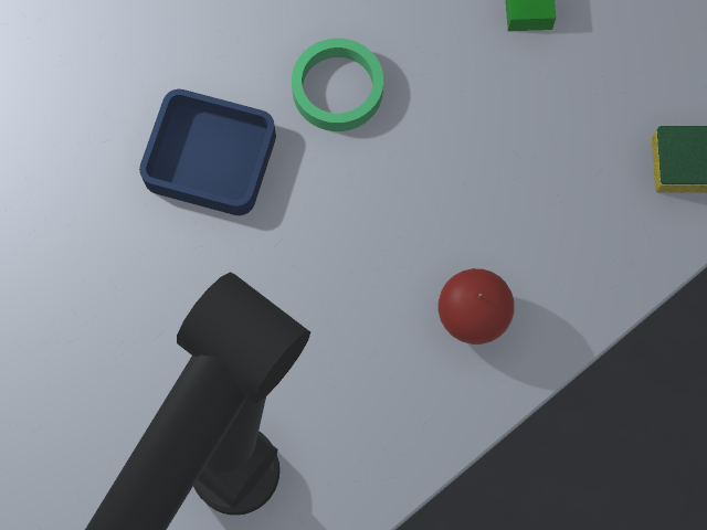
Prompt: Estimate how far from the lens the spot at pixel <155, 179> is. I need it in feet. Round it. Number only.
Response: 4

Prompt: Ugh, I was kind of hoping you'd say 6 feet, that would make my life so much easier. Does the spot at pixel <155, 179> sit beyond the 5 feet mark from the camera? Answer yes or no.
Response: no

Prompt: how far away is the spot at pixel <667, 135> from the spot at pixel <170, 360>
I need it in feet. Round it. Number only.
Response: 2

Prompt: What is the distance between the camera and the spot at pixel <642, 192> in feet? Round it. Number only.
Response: 4

